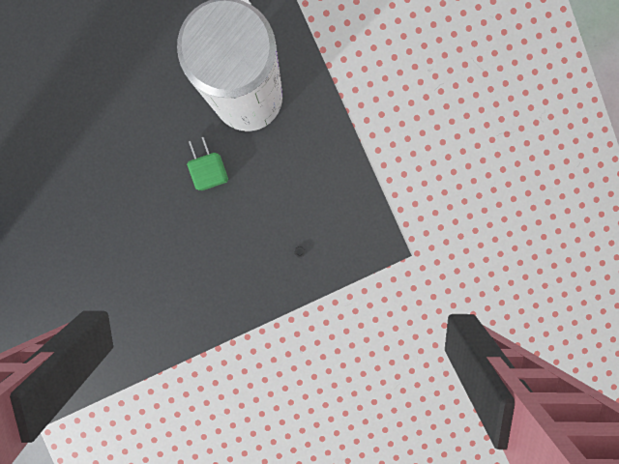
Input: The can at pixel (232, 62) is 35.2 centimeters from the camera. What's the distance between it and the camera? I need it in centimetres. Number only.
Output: 35.2
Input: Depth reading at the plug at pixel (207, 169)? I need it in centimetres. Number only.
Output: 48.8
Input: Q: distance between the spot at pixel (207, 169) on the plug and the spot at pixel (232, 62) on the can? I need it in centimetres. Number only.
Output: 16.3
